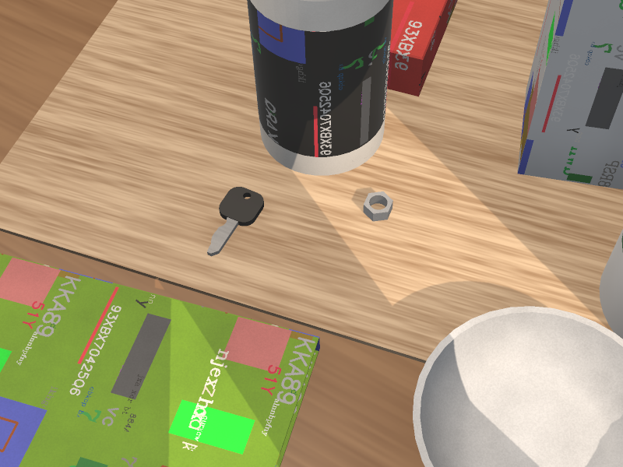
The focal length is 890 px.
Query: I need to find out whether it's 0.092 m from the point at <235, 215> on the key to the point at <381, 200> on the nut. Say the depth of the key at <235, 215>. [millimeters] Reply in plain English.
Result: Along the camera's viewing axis, the key at <235, 215> is 442 mm out.
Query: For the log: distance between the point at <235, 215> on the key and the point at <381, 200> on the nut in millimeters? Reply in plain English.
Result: In the real scene, the point at <235, 215> on the key and the point at <381, 200> on the nut are separated by 73 mm, point to point.
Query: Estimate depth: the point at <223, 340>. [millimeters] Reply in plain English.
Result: The point at <223, 340> has a depth from the camera of 396 mm.
